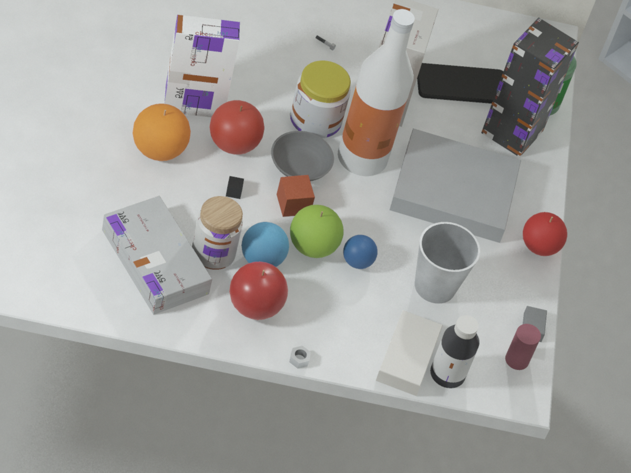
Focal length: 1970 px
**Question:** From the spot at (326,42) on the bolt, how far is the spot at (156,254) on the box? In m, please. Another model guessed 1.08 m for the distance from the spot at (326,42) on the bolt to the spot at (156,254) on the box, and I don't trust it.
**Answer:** About 0.52 m.

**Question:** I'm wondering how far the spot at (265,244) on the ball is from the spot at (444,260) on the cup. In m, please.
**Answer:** About 0.27 m.

